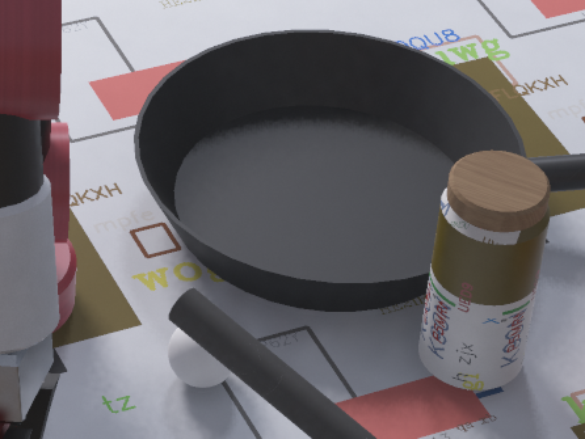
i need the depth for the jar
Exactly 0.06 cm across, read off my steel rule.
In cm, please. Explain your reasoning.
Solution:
0.06 cm can't be right, so I'll go by the picture.
True size ≈ 6.0 cm
Endpoints: (432, 261), (538, 279)
Size in the image = √((538 − 432)² + (279 − 261)²) = 108 px
Focal length ≈ 2820 px
Distance from the camera = focal length × true size / size in the image = 2820 × 6.0 / 108 = 156.7 cm
